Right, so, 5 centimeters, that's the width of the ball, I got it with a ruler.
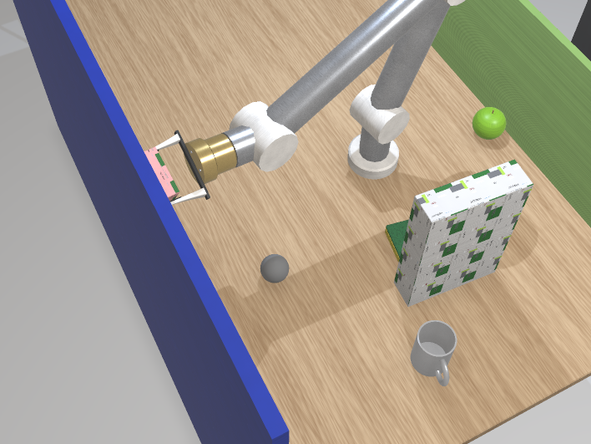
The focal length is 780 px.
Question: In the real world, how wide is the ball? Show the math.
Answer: True span ≈ 5.0 cm (as stated)
No estimate is needed, so the answer is 5.0 cm.
